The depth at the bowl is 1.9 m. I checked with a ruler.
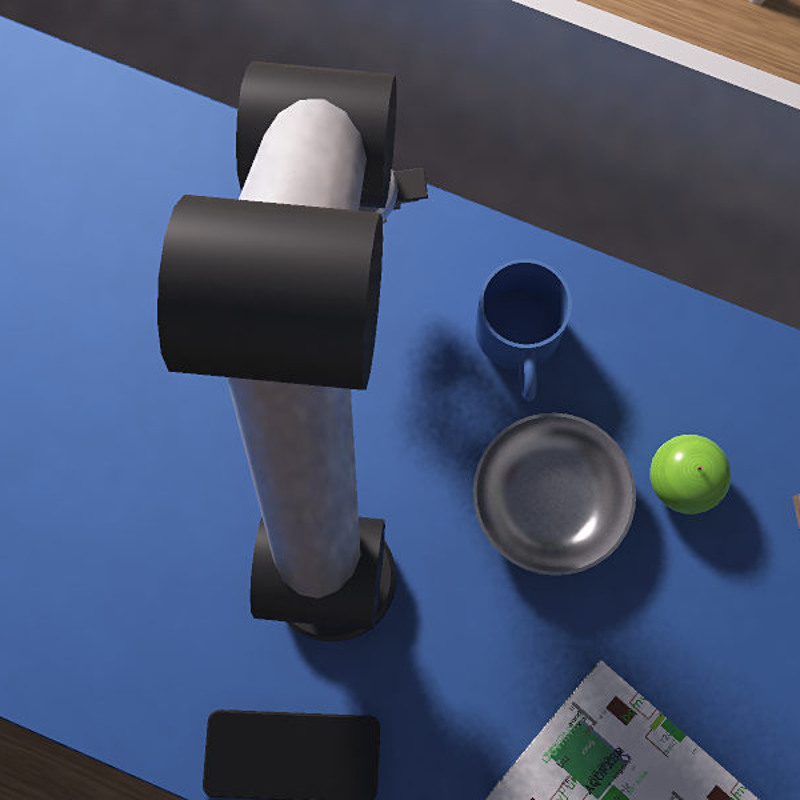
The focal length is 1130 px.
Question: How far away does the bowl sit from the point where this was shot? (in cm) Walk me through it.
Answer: Distance from the camera: about 190.0 cm (your figure)
No estimate is needed, so the answer is 190.0 cm.
